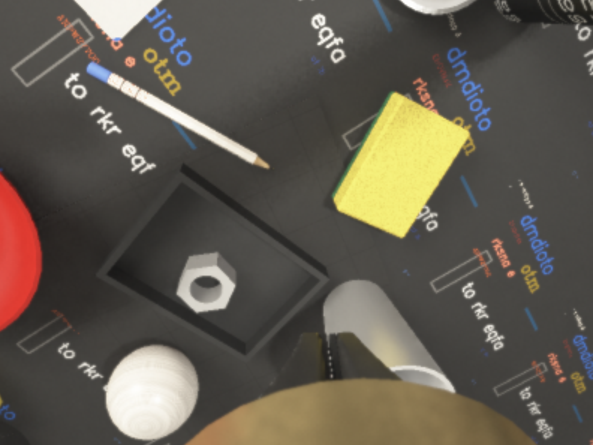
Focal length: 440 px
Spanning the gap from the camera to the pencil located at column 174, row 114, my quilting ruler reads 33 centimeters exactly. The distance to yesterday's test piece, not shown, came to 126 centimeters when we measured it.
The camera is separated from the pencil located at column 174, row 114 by 33 centimeters.
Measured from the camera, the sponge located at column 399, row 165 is 35 centimeters away.
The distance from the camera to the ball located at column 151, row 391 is 37 centimeters.
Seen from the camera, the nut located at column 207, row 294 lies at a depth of 40 centimeters.
